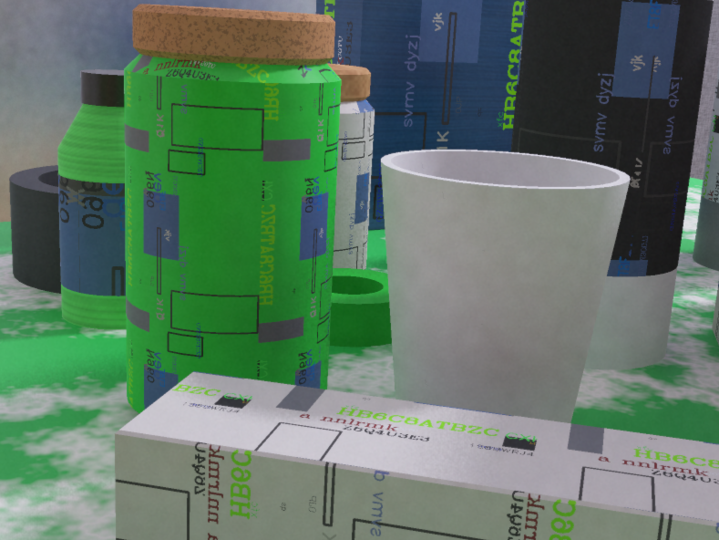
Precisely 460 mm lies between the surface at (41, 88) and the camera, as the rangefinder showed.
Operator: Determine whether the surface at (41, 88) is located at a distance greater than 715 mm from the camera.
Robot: nope
